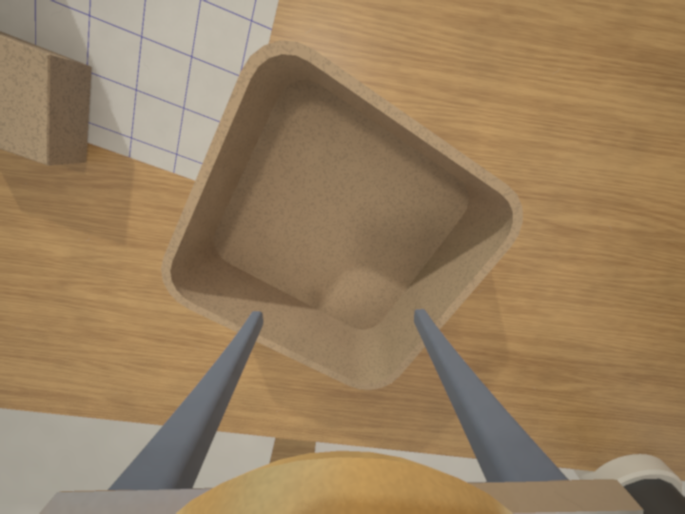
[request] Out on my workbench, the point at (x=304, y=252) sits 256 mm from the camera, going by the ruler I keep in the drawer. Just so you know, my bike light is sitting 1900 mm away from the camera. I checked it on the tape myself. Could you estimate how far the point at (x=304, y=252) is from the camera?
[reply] Using the given value, 256 mm.
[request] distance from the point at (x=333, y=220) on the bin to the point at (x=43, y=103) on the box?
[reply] It comes to 200 mm.
